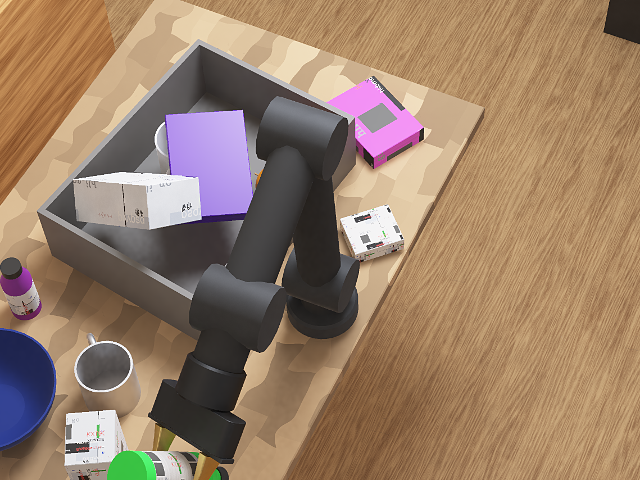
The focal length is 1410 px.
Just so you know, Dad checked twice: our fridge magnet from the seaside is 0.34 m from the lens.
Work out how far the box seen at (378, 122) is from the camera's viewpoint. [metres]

about 2.26 m

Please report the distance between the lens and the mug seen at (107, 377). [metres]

about 2.05 m

